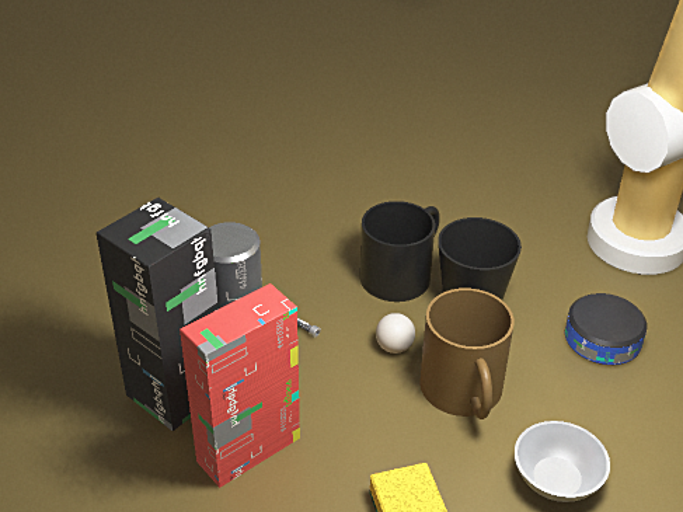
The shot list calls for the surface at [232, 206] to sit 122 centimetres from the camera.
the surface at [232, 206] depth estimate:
126 centimetres
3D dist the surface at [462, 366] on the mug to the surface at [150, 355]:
30 centimetres
